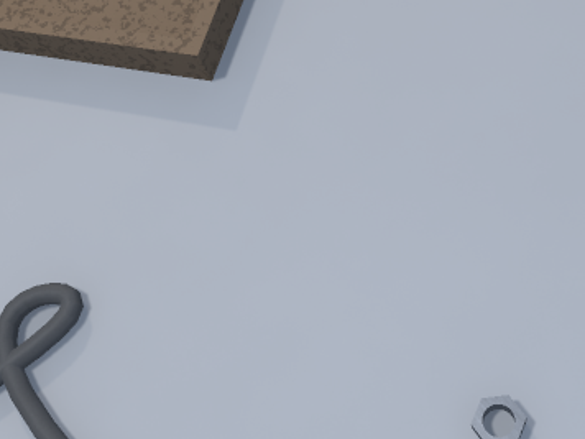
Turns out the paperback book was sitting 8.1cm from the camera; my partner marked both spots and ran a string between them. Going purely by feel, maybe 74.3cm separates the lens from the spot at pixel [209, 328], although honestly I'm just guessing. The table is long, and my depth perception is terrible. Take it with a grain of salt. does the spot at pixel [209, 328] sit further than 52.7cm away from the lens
no
